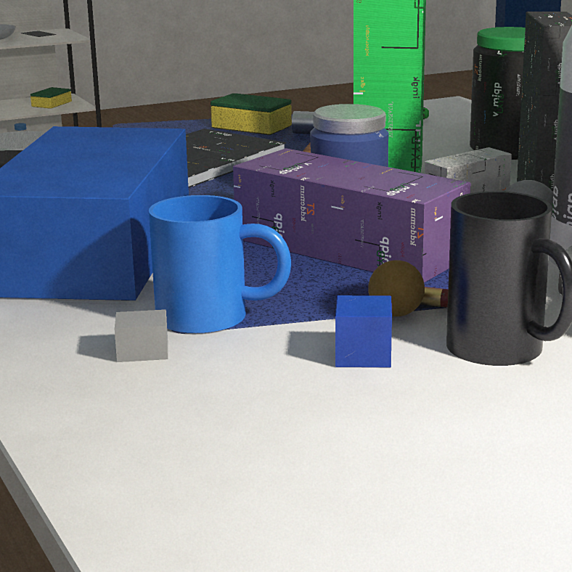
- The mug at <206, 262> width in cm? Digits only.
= 10
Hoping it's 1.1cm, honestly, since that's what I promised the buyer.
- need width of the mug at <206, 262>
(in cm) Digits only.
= 10
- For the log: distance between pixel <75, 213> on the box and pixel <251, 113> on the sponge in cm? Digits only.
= 55.4
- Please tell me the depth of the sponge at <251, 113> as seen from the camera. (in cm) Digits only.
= 141.4
